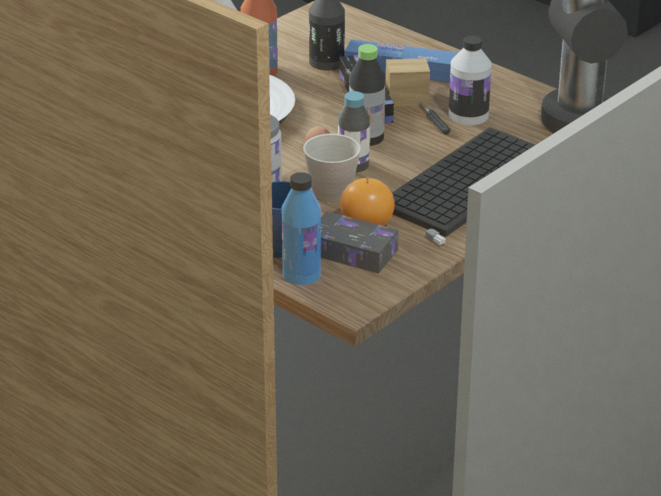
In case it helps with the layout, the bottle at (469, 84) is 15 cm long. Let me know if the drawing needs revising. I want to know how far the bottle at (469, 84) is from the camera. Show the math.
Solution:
Physical span = 15.0 cm (from the question)
Opposite edges: (467, 125), (472, 36)
Span in pixels = √((472 − 467)² + (125 − 36)²) = 89 px
Focal length ≈ 1790 px
Distance from the camera = focal length × physical span / span in pixels = 1790 × 15.0 / 89 = 301.7 cm
